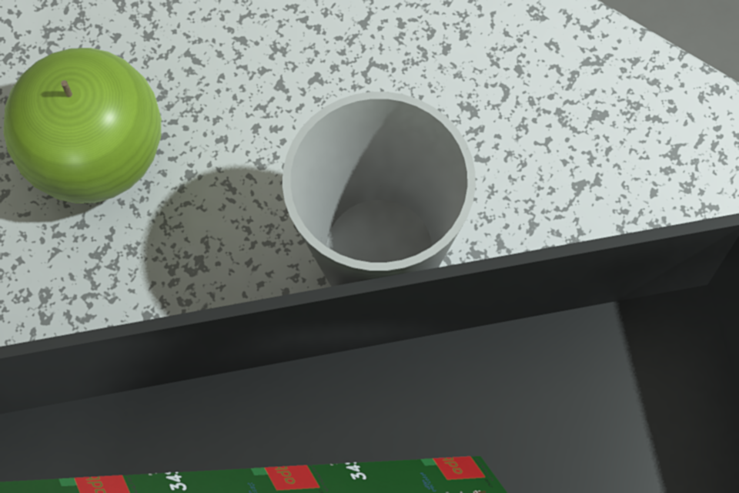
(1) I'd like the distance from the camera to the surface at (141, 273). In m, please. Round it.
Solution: about 0.64 m
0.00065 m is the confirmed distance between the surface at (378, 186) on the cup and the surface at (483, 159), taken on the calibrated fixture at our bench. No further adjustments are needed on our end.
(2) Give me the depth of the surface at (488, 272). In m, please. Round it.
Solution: about 0.56 m
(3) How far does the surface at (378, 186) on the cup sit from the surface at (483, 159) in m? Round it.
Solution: About 0.05 m, going by the photo. Is 0.00065 m a typo?
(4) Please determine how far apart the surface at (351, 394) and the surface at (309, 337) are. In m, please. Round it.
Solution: about 0.04 m
